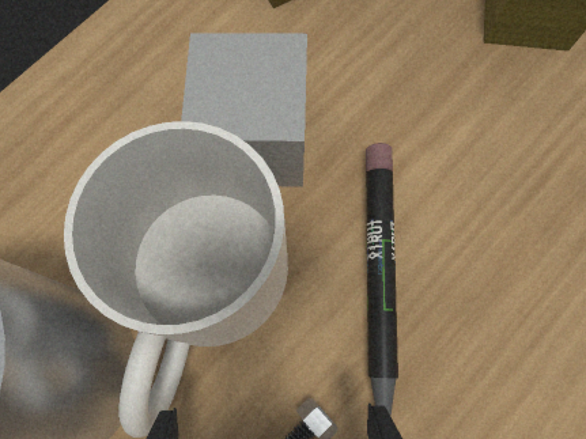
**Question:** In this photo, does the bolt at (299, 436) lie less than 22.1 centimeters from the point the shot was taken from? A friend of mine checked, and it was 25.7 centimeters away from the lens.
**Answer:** no

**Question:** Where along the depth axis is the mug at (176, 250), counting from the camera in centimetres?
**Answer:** 29.5

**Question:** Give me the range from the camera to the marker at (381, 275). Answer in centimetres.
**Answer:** 27.9

